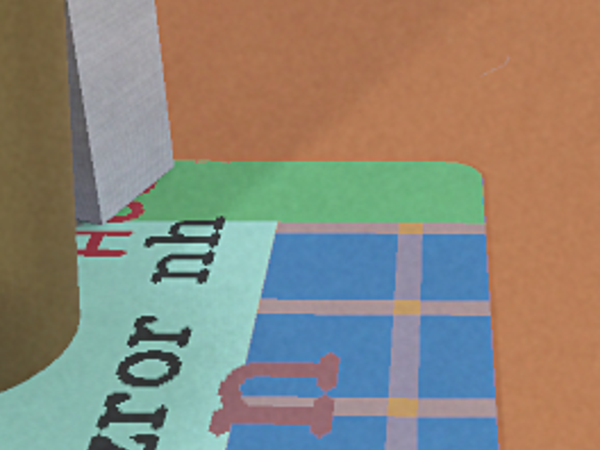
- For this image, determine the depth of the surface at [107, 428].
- 21cm
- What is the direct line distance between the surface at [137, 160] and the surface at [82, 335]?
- 5.6cm
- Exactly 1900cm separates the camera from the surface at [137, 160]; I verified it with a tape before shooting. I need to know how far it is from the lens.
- I think there's been a mix-up: it looks like 27.8cm, not 1900cm.
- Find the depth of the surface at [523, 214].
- 26.9cm
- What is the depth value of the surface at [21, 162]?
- 20.3cm
